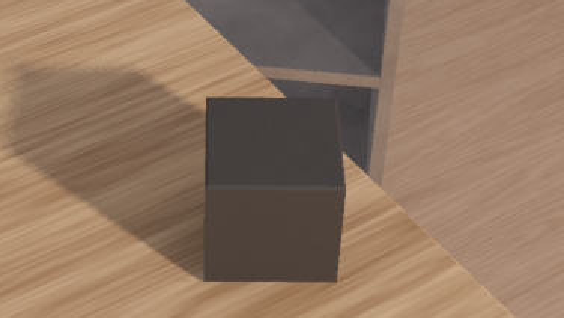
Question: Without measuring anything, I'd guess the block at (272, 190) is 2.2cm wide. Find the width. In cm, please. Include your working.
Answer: Depth ≈ 46.4 cm
Opposite edges: (204, 188), (344, 190)
Size in the image = √((344 − 204)² + (190 − 188)²) = 140 px
Focal length ≈ 1460 px
Physical size = depth × size in the image ÷ focal length = 46.4 × 140 ÷ 1460 = 4.4 cm
